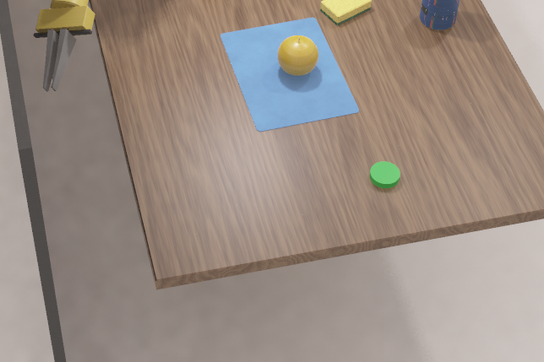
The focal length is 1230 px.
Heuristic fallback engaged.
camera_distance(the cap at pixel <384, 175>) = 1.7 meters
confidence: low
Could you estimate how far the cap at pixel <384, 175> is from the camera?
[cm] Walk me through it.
True span ≈ 5.3 cm
Endpoints: (370, 174), (399, 174)
Span in pixels = 399 - 370 = 29 px
Distance from the camera = focal length · true span / span in pixels = 1230 · 5.3 / 29 = 224.8 cm
